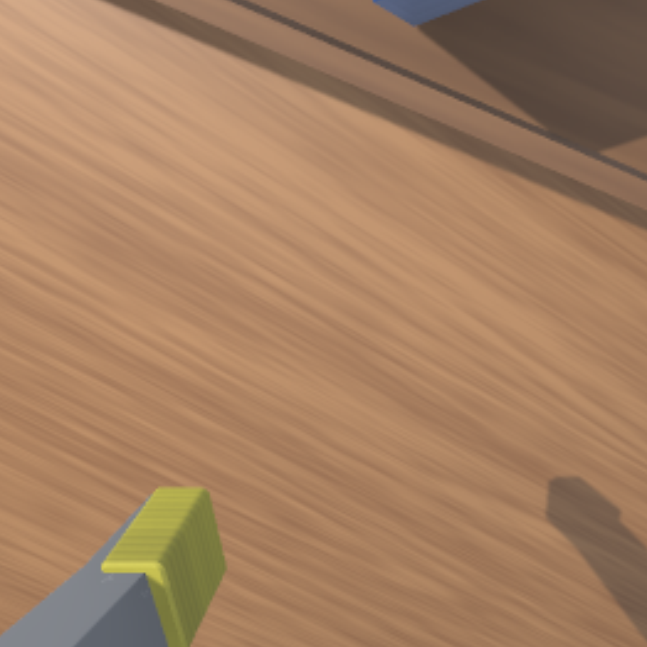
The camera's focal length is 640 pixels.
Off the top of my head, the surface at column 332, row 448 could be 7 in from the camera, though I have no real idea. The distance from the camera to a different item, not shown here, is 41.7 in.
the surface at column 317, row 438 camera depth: 8.4 in.
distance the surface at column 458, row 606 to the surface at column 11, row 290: 7.1 in.
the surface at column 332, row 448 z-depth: 8.4 in.
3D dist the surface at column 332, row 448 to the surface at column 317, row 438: 0.2 in.
